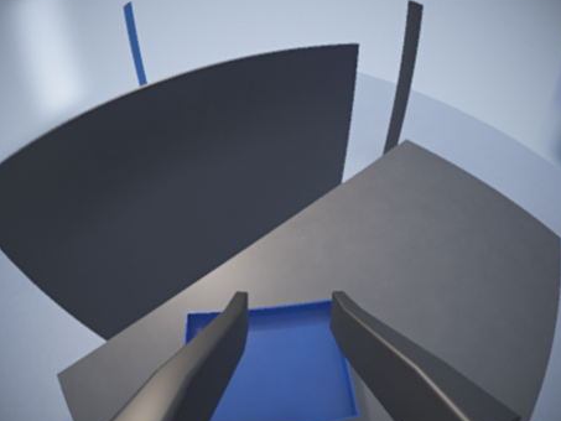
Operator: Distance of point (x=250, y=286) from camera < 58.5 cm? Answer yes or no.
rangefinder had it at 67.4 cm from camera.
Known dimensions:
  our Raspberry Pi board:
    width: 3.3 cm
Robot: No.
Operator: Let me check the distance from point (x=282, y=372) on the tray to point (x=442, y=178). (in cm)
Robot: 101.3 cm.
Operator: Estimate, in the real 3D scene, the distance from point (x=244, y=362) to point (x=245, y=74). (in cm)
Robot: 90.5 cm.
